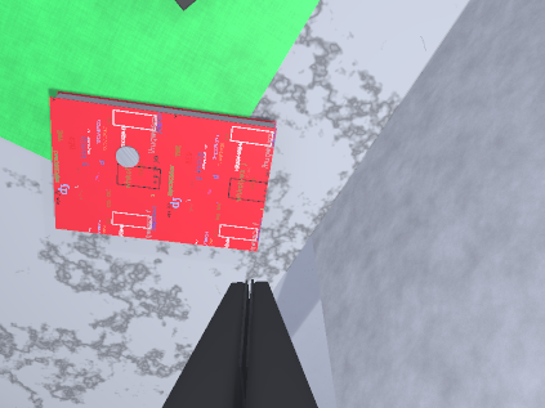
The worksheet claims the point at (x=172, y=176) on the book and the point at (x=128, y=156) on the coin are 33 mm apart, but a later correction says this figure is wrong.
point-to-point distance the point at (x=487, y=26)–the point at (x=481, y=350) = 668 mm
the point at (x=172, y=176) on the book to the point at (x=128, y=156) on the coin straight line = 40 mm
